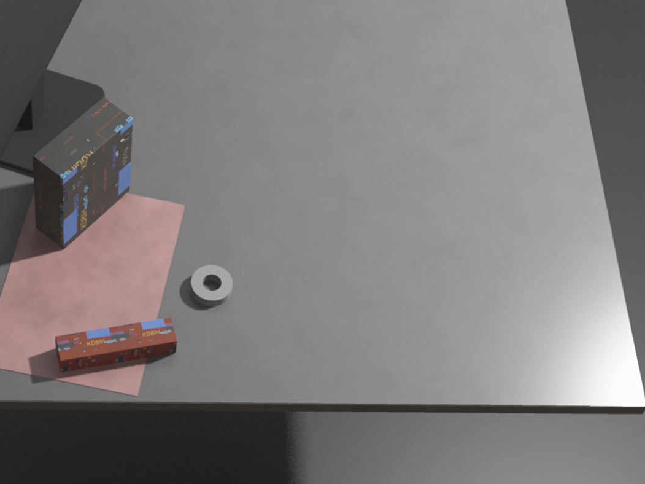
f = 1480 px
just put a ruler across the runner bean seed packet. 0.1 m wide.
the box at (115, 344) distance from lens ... 2.34 m
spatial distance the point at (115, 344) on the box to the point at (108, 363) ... 0.04 m
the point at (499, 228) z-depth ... 2.62 m
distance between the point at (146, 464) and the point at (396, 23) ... 1.14 m
